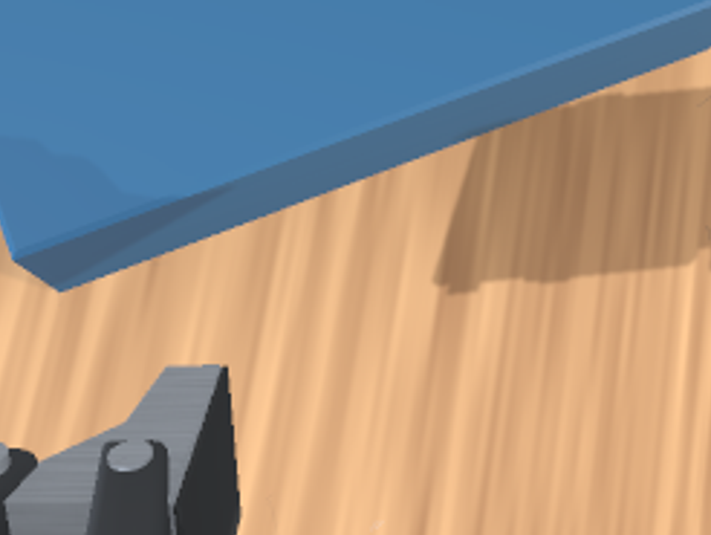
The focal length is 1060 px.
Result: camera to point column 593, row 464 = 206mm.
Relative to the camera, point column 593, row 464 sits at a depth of 206mm.
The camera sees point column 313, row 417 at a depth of 200mm.
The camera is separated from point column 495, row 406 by 205mm.
